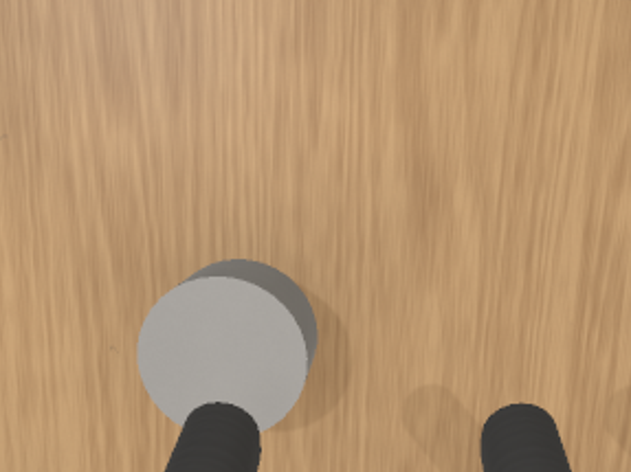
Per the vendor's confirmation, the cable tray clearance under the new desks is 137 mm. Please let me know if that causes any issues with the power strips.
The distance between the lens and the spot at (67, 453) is 245 mm.
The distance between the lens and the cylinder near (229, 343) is 207 mm.
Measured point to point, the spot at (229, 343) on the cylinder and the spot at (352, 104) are 74 mm apart.
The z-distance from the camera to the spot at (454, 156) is 220 mm.
